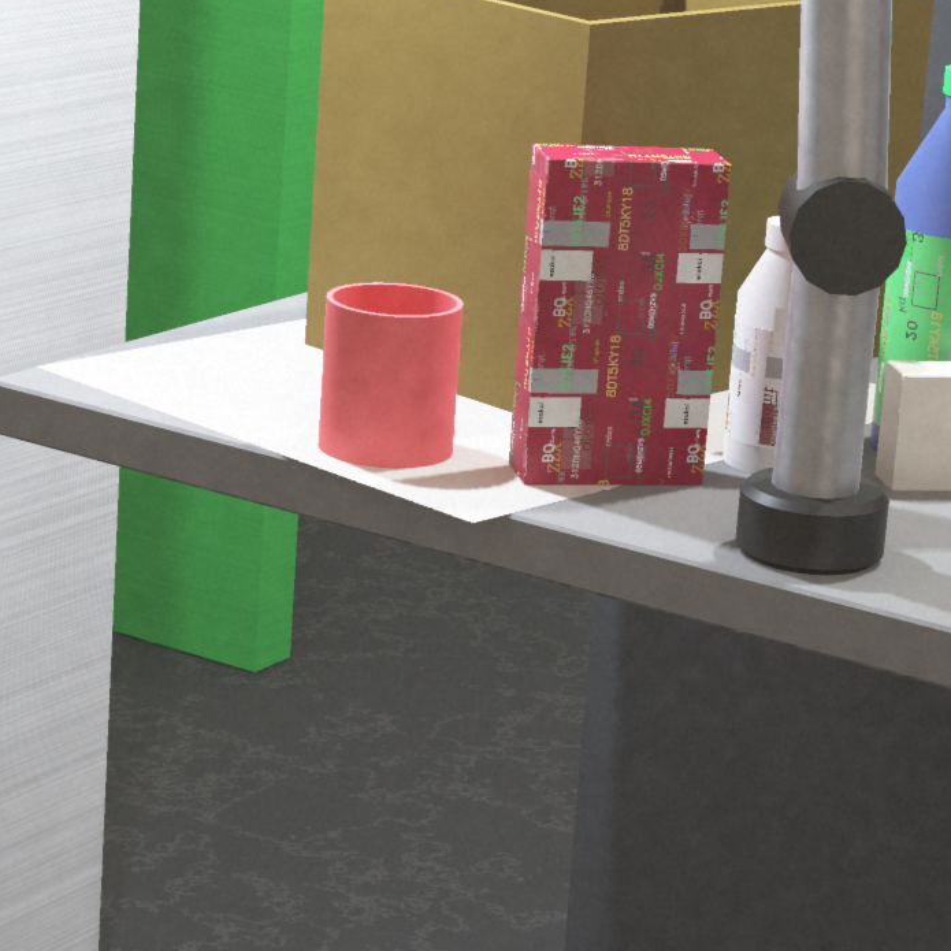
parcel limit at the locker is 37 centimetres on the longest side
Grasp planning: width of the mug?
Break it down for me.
Depth ~ 177.7 cm
Endpoints: (322, 371), (457, 379)
Size in pixels = sqrt((457 - 322)**2 + (379 - 371)**2) = 135 px
Focal length ~ 3480 px
Actual size = depth * size in pixels / focal length = 177.7 * 135 / 3480 = 6.9 cm
